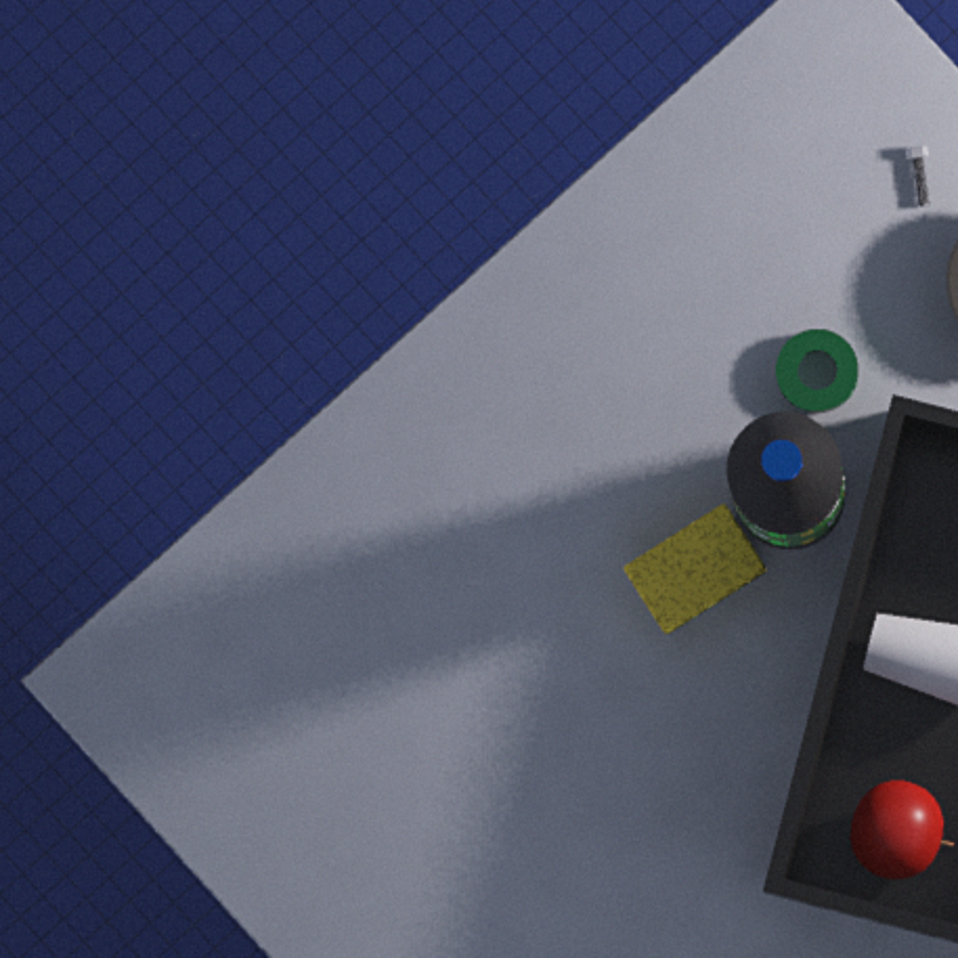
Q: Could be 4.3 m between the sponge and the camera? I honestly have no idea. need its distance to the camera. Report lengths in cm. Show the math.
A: True size ≈ 9.5 cm
Endpoints: (644, 601), (744, 537)
Size in pixels = √((744 - 644)² + (601 - 537)²) = 119 px
Focal length ≈ 6150 px
Depth = focal length × true size / size in pixels = 6150 × 9.5 / 119 = 491.0 cm
